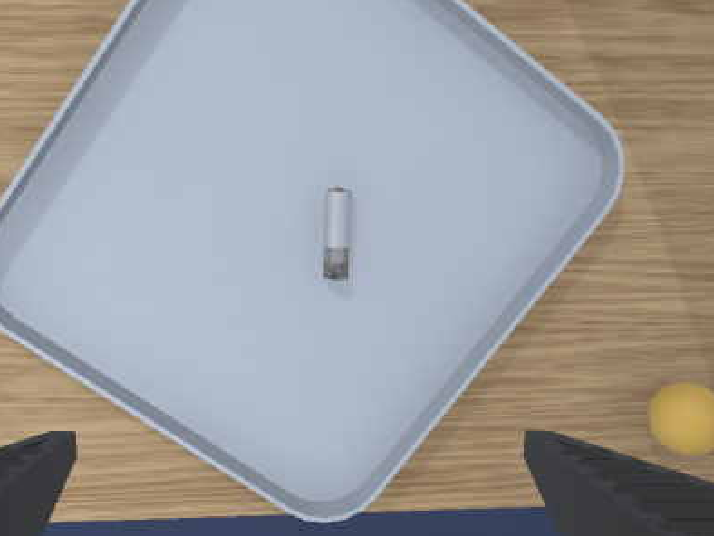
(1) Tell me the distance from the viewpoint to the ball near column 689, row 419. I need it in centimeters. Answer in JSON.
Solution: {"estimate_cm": 41}
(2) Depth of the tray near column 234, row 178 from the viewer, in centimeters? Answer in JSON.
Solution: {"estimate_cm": 38}
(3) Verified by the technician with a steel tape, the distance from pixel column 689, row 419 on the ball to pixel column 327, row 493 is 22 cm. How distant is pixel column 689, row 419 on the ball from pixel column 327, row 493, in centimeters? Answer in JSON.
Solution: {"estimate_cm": 22}
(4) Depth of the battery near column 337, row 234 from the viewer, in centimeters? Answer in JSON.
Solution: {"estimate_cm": 39}
